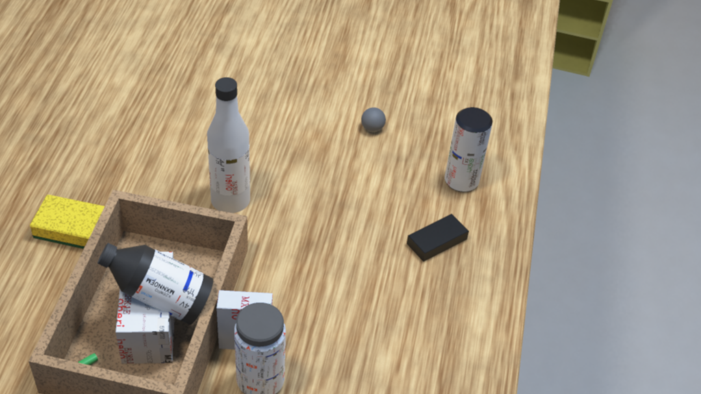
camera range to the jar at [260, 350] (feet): 4
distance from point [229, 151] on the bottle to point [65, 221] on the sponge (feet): 0.9
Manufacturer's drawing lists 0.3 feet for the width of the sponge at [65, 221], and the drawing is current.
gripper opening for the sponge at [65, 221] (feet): 0.3
